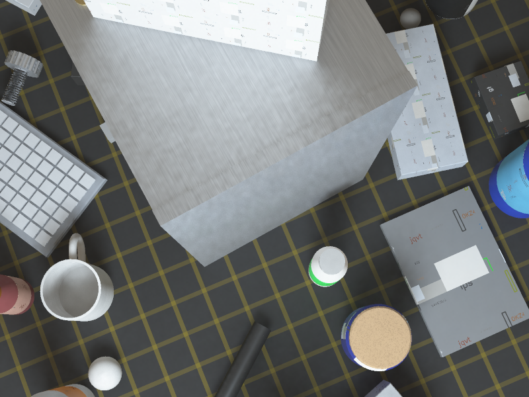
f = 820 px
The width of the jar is 8.4 centimeters.
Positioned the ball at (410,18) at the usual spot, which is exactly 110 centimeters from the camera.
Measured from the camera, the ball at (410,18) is 110 centimeters away.
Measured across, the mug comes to 7.9 centimeters.
